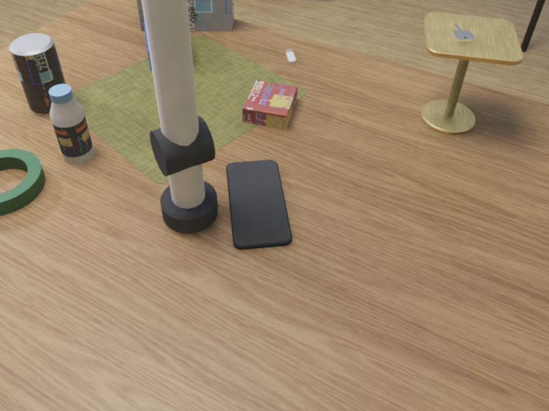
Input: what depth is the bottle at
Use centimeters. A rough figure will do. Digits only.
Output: 75
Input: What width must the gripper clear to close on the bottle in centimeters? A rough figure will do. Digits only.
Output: 4
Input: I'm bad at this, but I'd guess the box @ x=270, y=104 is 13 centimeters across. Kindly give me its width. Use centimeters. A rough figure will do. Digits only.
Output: 8
